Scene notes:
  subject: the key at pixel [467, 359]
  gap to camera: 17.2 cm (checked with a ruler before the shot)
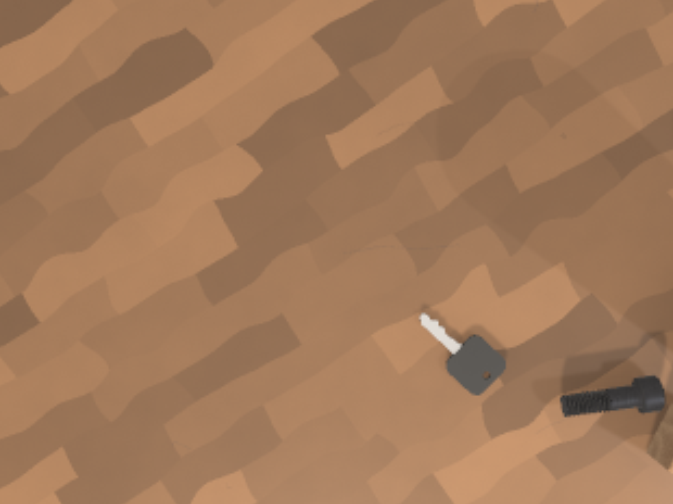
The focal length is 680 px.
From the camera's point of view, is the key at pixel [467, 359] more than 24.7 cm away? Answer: no
